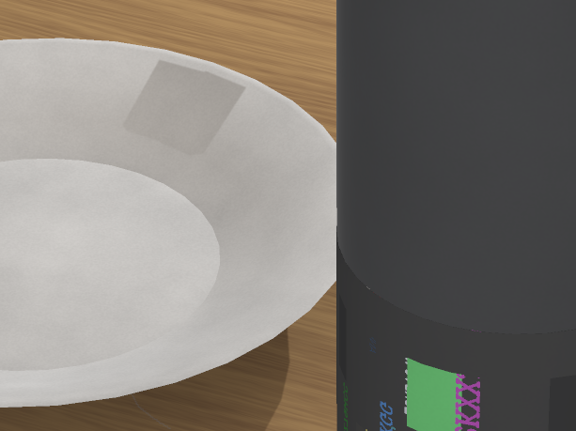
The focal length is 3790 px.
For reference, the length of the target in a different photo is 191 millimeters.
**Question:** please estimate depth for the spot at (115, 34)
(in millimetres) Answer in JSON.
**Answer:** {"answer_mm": 1318}

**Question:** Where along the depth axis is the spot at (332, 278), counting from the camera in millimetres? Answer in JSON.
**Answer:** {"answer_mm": 1153}

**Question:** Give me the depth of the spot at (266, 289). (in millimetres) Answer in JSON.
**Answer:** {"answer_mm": 1167}

